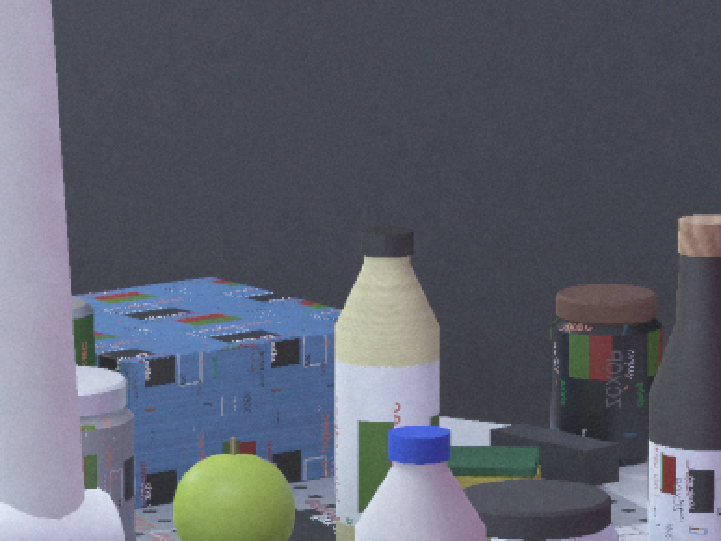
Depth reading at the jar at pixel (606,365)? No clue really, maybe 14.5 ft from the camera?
10.7 ft

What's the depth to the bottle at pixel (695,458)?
9.2 ft

